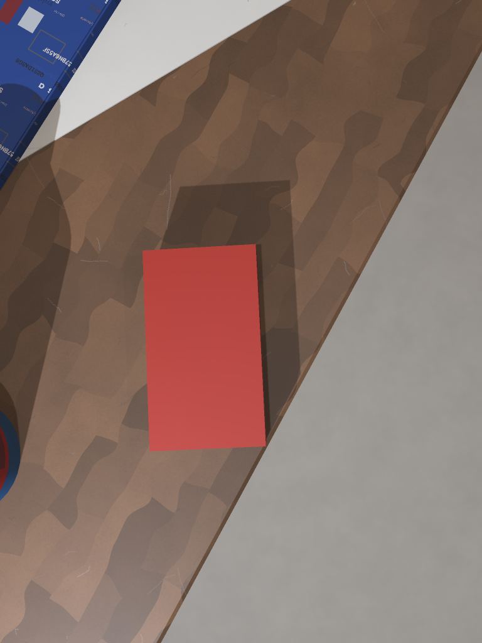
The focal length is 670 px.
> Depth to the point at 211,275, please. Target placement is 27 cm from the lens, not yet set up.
30.5 cm
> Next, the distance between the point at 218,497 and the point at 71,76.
23 cm
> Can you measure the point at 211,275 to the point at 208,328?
2.4 cm
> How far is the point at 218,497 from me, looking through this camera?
33 cm
